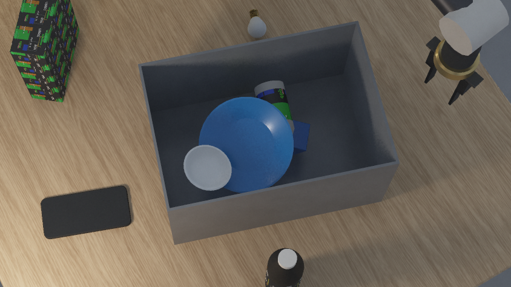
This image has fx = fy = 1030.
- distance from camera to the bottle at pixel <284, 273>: 165 cm
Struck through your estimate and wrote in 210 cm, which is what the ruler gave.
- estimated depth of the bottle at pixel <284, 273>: 210 cm
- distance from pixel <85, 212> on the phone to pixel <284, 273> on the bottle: 51 cm
